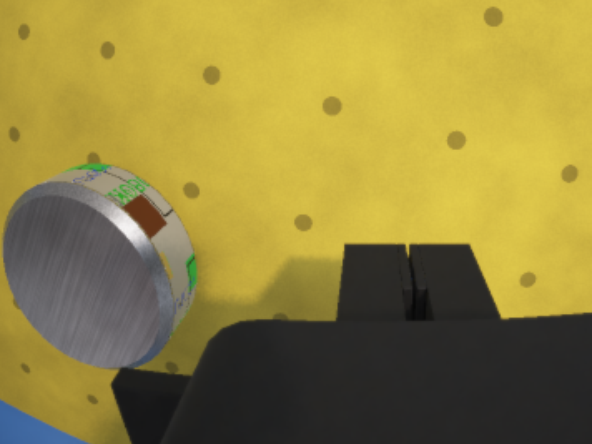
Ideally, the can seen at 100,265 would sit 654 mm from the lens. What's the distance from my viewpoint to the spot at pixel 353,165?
Maybe 186 mm.
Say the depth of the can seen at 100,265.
182 mm from the camera.
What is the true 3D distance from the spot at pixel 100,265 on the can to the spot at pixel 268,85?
It's about 93 mm.
